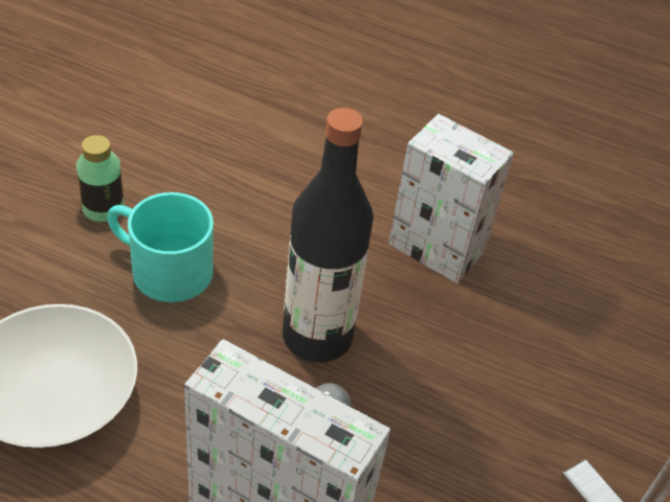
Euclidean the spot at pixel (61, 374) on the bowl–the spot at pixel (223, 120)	0.425 meters
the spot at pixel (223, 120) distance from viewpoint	1.284 meters
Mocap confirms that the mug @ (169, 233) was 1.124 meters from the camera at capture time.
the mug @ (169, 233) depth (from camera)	1.124 meters
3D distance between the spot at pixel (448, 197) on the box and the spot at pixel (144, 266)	0.327 meters
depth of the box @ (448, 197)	1.06 meters
